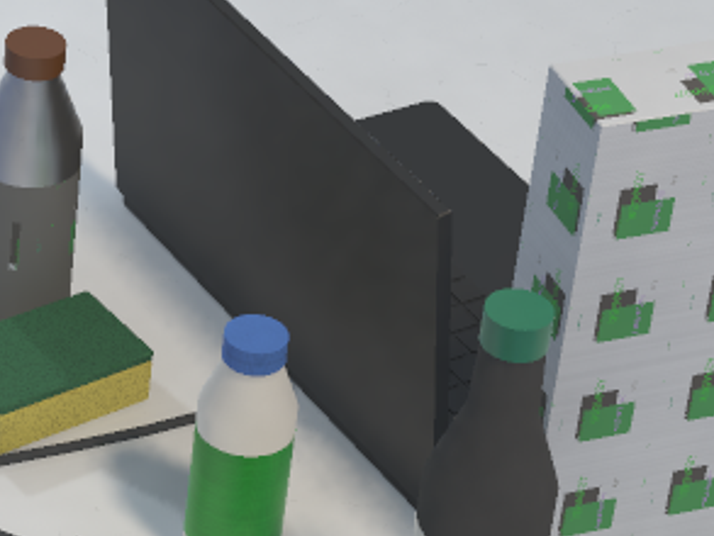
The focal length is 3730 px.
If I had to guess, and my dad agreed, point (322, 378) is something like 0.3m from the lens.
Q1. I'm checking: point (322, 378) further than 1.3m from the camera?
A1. Yes.

